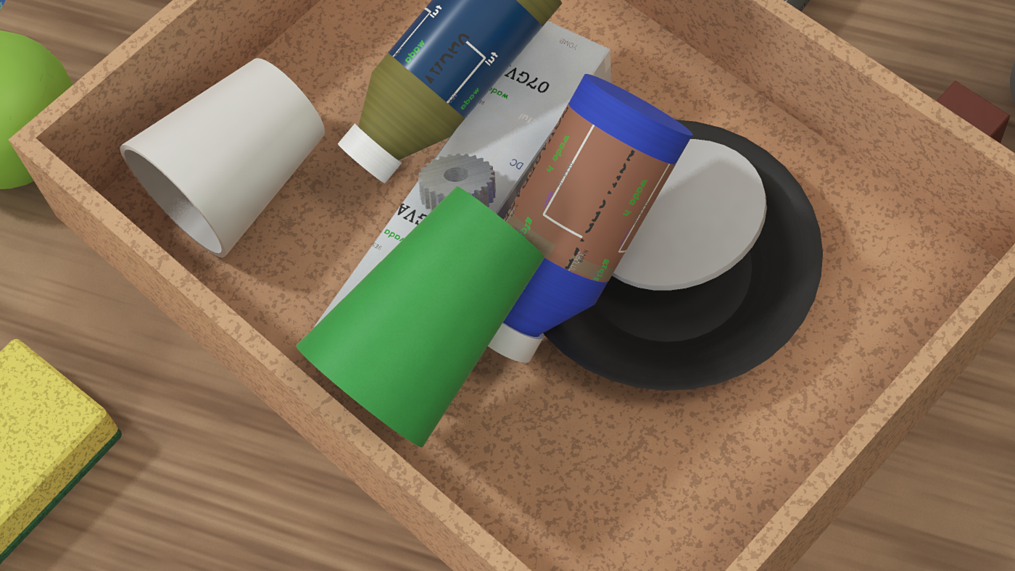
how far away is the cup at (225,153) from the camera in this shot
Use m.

Approximately 0.801 m.

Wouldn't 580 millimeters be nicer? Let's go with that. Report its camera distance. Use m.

0.801 m from the camera.

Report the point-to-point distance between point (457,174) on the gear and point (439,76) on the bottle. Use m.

approx 0.047 m

